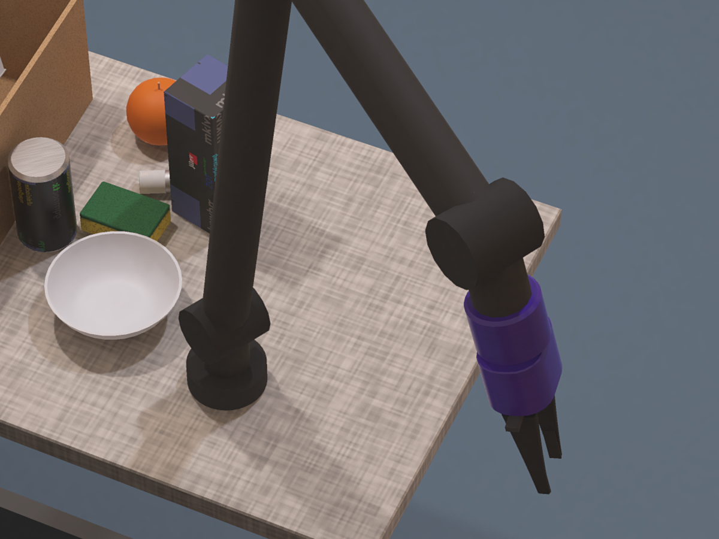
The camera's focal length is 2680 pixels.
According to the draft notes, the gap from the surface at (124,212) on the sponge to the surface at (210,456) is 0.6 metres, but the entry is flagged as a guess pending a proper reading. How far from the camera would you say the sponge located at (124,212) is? About 2.9 metres from the camera.
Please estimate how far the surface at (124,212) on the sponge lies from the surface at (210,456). About 0.3 metres apart.
